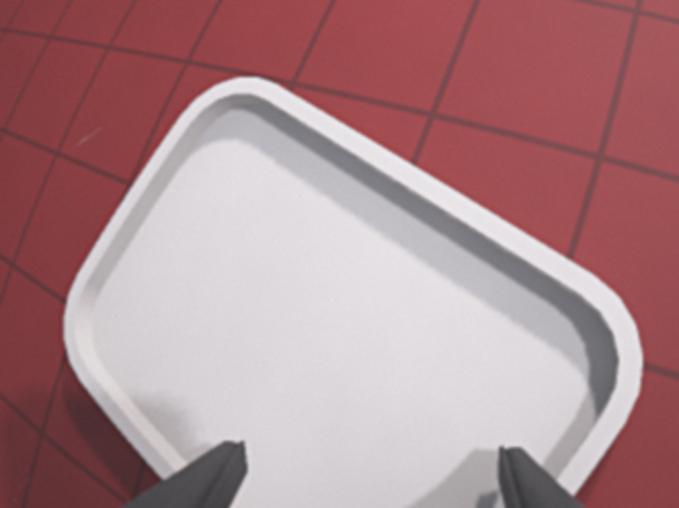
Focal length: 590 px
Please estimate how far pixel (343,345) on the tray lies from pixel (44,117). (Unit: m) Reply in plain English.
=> From pixel (343,345) on the tray to pixel (44,117) it is 0.169 m.
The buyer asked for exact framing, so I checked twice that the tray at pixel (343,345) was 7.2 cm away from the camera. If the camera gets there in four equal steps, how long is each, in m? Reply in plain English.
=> Going by the figure you gave, it's 0.018 m.
